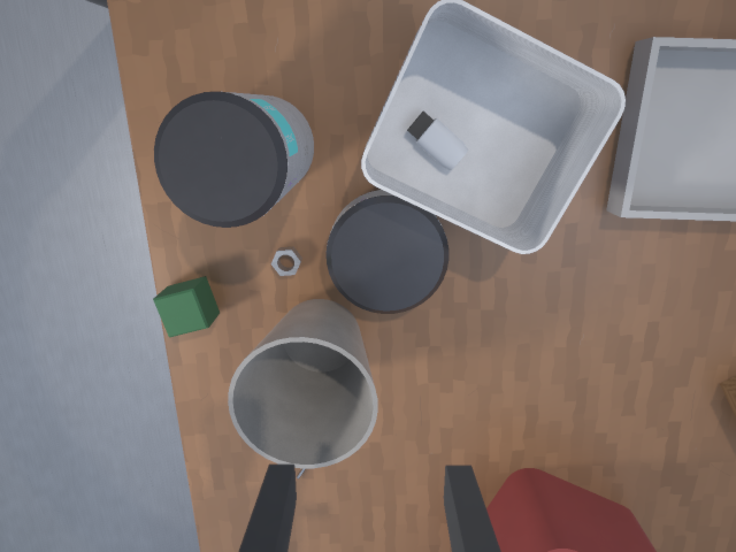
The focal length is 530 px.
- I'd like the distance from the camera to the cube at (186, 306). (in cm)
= 37.7
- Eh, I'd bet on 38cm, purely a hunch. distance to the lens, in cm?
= 37.7
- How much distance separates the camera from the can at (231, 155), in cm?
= 25.5
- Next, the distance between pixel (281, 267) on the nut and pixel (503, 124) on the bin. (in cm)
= 18.8
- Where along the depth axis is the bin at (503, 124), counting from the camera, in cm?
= 36.2
